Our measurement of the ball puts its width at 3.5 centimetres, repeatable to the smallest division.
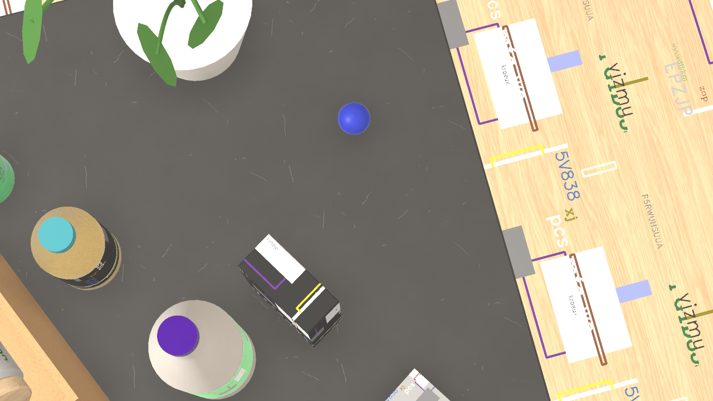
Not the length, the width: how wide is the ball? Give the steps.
Actual size ≈ 3.5 cm (as stated)
Answer: 3.5 cm
